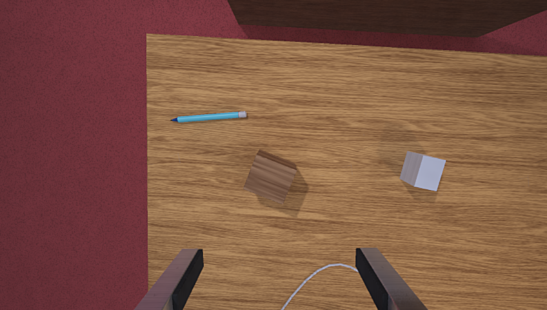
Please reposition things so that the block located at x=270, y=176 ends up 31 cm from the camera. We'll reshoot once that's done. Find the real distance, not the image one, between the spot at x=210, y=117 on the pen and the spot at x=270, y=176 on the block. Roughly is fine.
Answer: Measured point to point, the spot at x=210, y=117 on the pen and the spot at x=270, y=176 on the block are 14 cm apart.
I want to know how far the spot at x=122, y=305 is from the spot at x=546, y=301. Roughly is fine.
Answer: Between the spot at x=122, y=305 and the spot at x=546, y=301, the distance is 180 cm.
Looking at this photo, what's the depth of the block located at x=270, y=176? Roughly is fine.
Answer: The range from the camera to the block located at x=270, y=176 is 39 cm.
